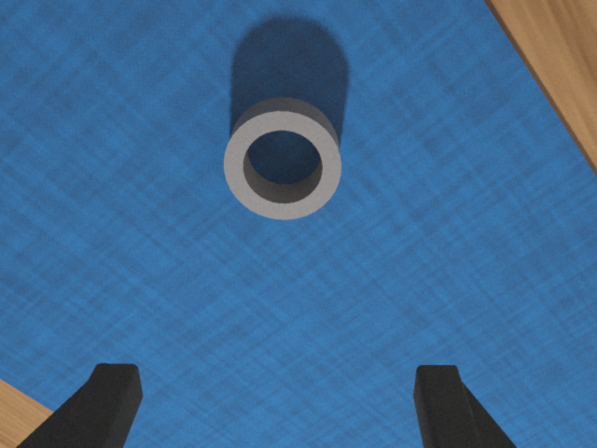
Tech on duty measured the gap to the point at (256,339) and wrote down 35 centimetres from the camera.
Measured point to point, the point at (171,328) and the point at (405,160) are 18 centimetres apart.
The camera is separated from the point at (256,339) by 35 centimetres.
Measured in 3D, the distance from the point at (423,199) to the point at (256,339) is 14 centimetres.
